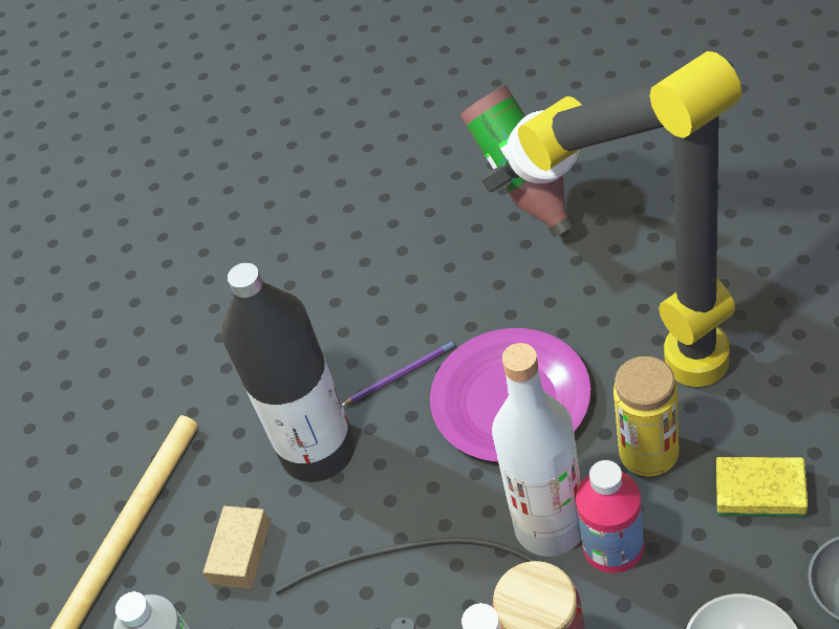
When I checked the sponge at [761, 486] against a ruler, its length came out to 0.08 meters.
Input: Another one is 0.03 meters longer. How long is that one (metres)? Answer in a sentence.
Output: That comes to 0.11 meters.
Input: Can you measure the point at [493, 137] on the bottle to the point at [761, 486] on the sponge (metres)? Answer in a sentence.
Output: The distance from the point at [493, 137] on the bottle to the point at [761, 486] on the sponge is 0.46 meters.
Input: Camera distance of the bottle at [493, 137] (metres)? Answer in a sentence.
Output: The z-distance from the camera to the bottle at [493, 137] is 1.4 meters.
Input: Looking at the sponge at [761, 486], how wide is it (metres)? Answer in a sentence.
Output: The width across the sponge at [761, 486] works out to 0.06 meters.
